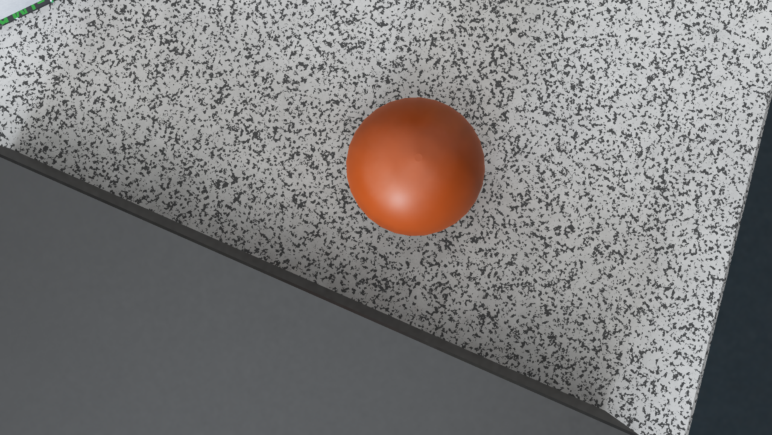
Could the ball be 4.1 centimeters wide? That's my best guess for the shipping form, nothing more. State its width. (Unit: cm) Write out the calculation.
Distance from the camera ≈ 22.3 cm
Opposite edges: (355, 198), (476, 134)
Span in the image = √((476 - 355)² + (198 - 134)²) = 137 px
Focal length ≈ 700 px
Real span = distance from the camera · span in the image / focal length = 22.3 · 137 / 700 = 4.4 cm
